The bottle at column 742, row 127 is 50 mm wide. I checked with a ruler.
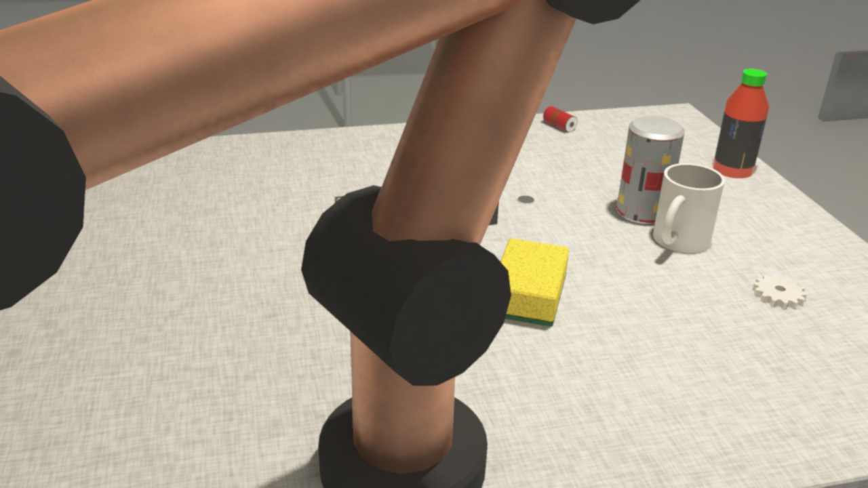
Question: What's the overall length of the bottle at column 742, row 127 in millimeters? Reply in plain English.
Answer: 136 mm end to end.

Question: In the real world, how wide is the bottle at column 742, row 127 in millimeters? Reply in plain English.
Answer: Based on your figure, 50 mm.

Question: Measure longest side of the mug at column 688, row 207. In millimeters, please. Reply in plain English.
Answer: 100 mm end to end.

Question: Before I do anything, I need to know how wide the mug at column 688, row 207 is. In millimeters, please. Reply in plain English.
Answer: 60 mm wide.

